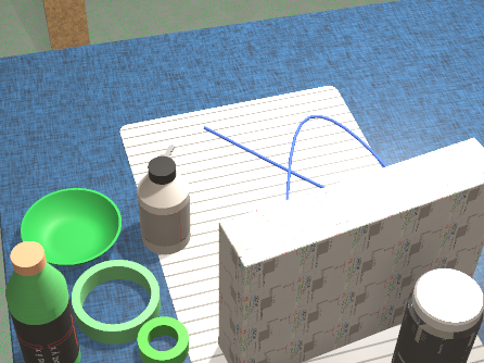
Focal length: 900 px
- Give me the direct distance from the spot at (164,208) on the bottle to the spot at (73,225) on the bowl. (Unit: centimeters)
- 14.1 centimeters
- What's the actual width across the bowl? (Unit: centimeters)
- 11.3 centimeters
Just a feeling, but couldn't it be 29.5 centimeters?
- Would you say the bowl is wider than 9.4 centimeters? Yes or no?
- yes
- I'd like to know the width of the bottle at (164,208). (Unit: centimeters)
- 5.4 centimeters
